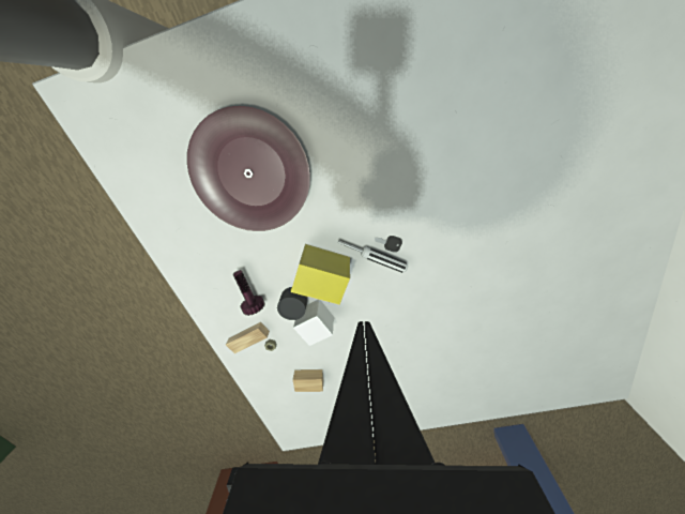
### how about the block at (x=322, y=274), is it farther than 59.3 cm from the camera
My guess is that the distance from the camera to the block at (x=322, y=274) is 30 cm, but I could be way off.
no

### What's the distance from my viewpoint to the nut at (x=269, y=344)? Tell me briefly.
Depth: 51.8 cm.

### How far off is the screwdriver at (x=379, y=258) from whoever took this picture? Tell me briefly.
Maybe 42.2 cm.

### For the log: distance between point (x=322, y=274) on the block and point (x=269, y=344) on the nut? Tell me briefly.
roughly 22.3 cm

